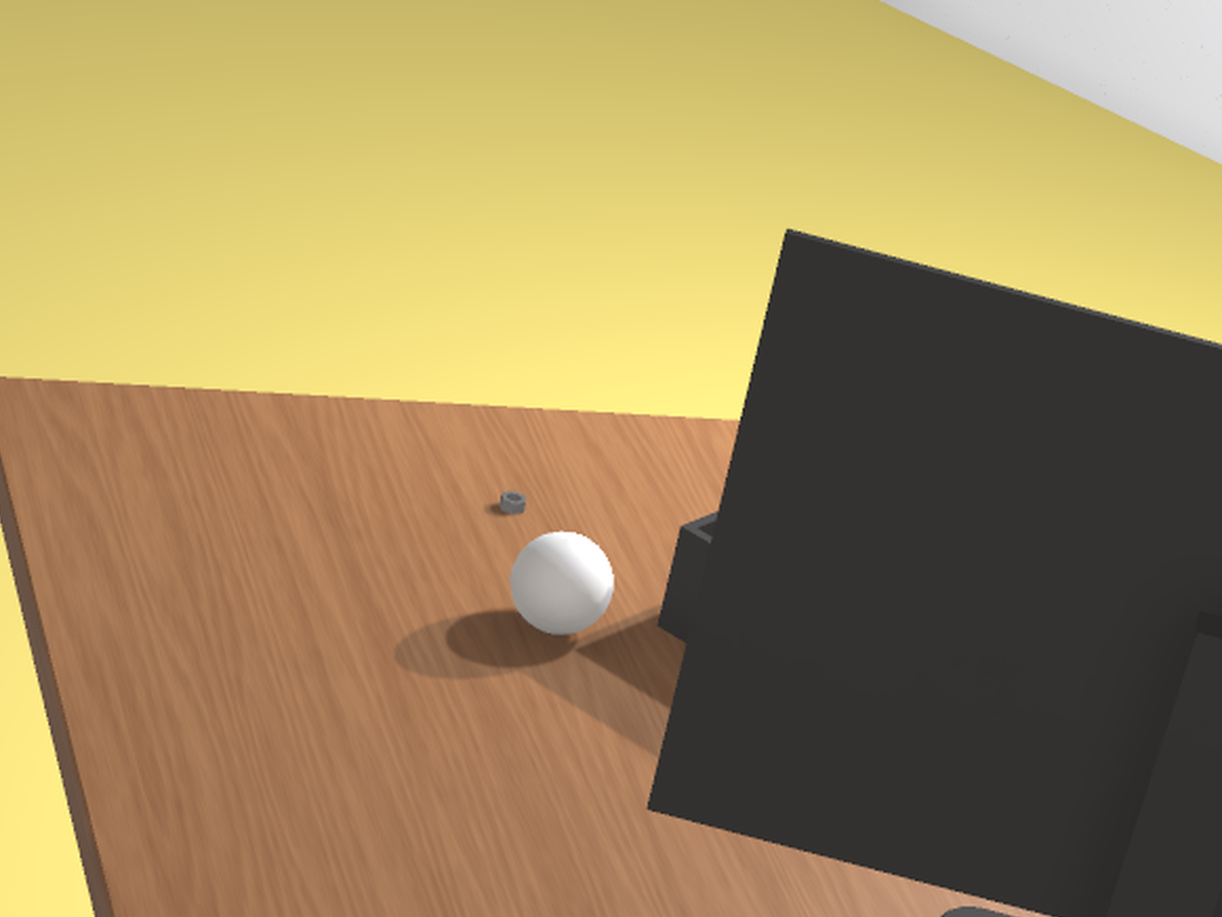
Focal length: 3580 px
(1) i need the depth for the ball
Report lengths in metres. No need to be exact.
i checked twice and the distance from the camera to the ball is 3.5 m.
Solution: I'll go with the given 3.5 m.
